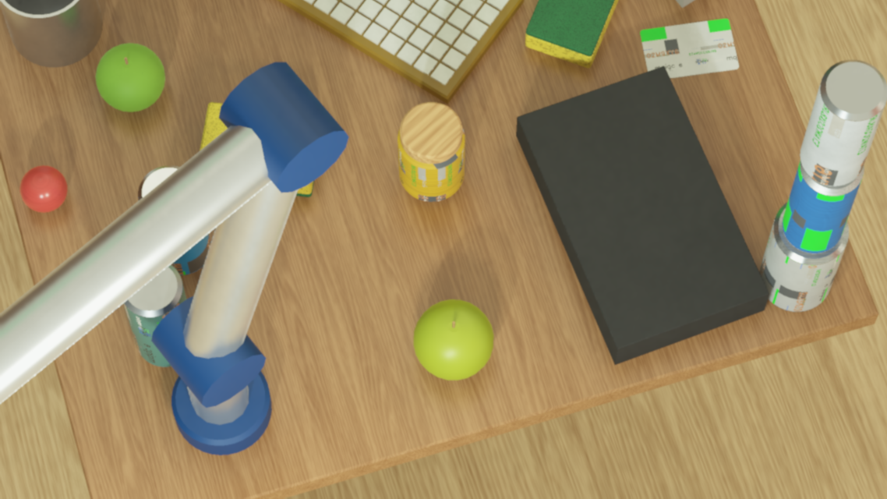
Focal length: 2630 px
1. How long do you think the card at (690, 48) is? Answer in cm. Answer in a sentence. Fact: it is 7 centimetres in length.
That's given as 7 centimetres.
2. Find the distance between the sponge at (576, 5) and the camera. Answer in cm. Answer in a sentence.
The camera is 202 centimetres from the sponge at (576, 5).
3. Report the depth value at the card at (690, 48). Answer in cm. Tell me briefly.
203 centimetres from the camera.
